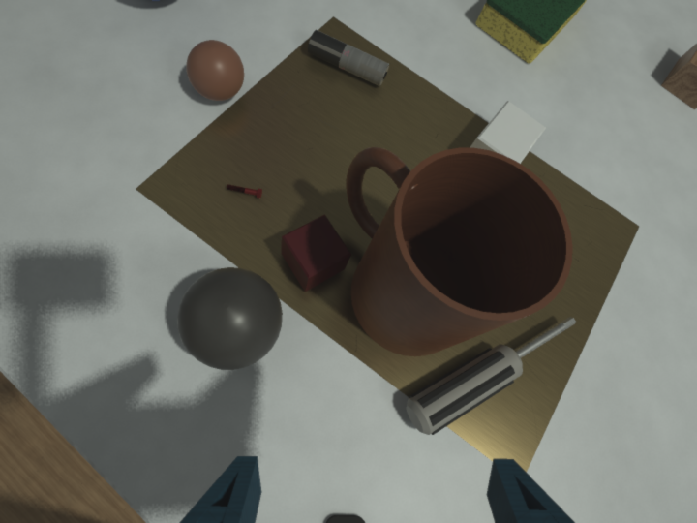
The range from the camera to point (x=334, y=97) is 33.6 centimeters.
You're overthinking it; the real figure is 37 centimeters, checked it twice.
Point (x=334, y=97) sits 37 centimeters from the camera.
